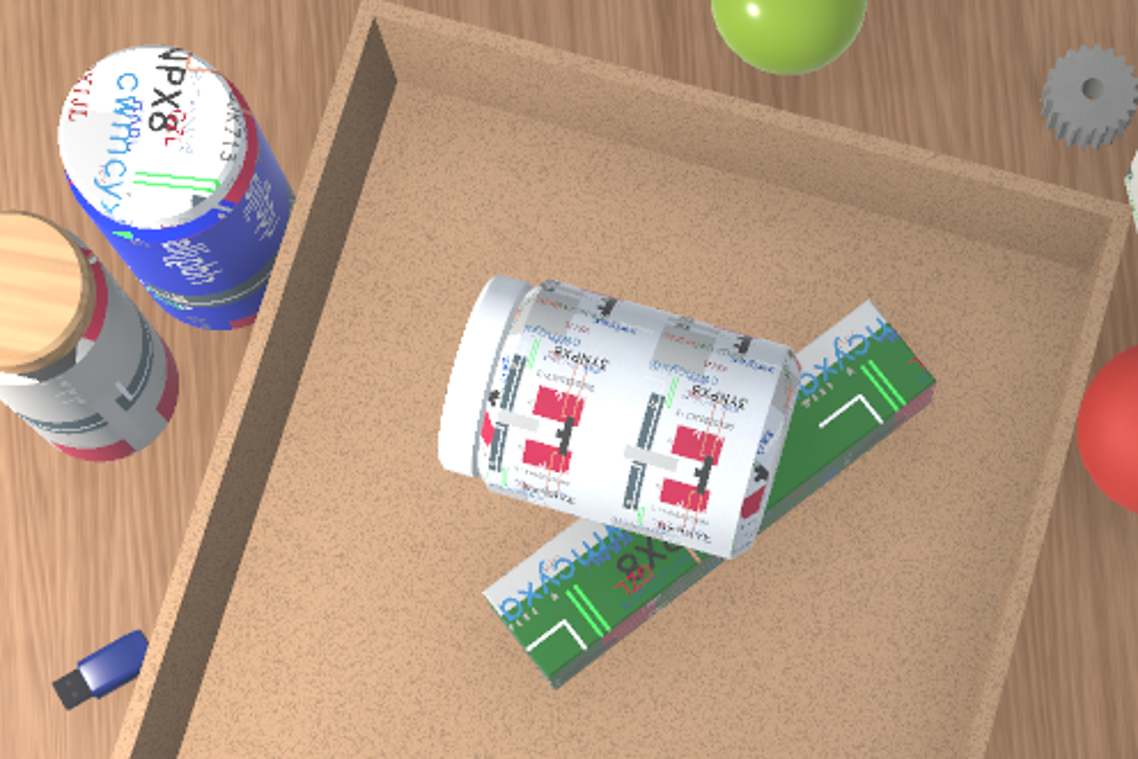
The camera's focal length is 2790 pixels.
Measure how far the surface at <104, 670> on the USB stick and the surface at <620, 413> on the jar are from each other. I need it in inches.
Straight-line distance, the surface at <104, 670> on the USB stick to the surface at <620, 413> on the jar: 9.6 in.
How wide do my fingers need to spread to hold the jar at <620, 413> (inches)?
The jar at <620, 413> measures 3.1 in across.
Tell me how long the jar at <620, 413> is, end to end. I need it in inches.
The span of the jar at <620, 413> along its longest direction is 4.6 in.
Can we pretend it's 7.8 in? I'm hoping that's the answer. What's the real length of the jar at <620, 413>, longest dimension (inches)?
The longest visible dimension of the jar at <620, 413> is 4.6 in.
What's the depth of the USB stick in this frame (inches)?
The USB stick sits 42.2 in from the camera.
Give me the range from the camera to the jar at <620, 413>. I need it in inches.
Measured from the camera, the jar at <620, 413> is 38.4 in away.
